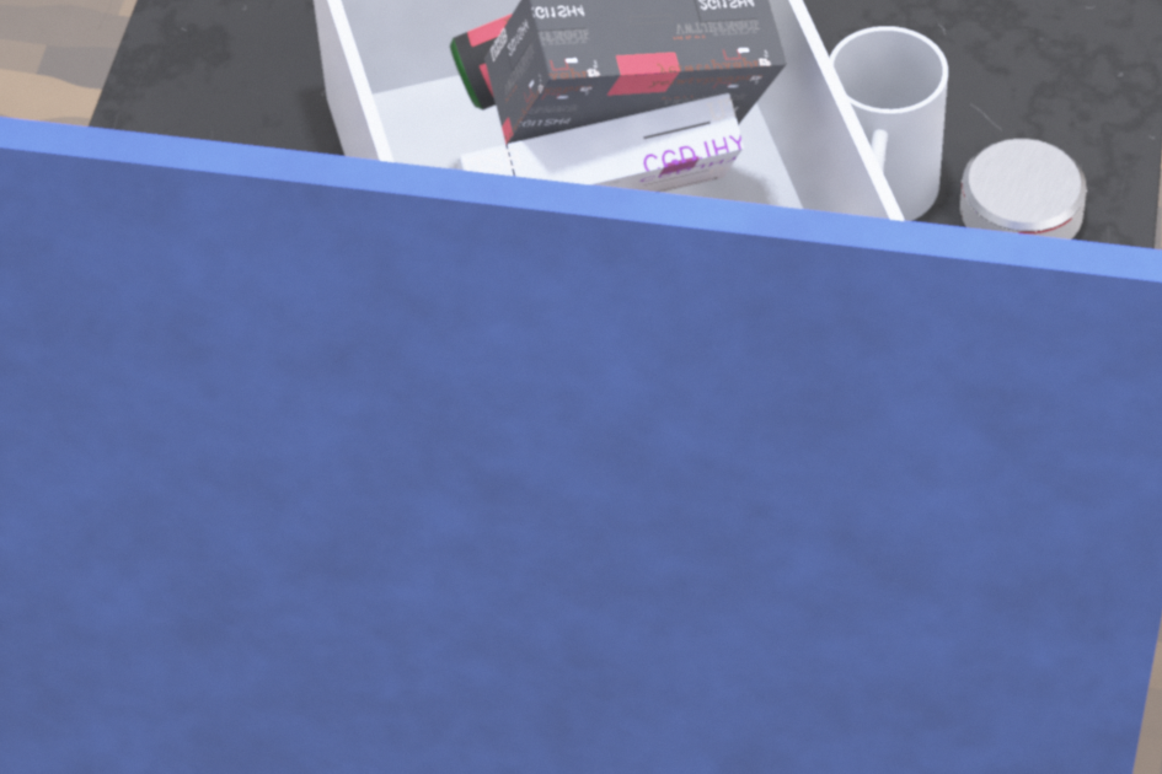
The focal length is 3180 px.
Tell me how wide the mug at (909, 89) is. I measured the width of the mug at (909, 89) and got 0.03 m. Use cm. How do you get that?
Actual span ~ 3.0 cm (from the question)
Answer: 3.0 cm
